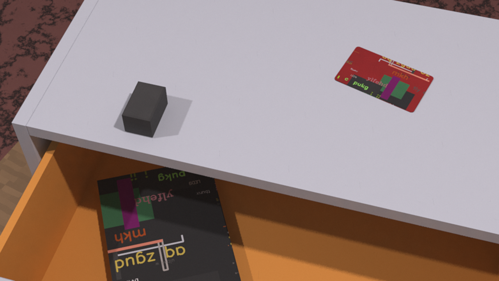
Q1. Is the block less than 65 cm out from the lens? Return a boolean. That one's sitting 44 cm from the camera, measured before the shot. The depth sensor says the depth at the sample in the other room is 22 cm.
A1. true

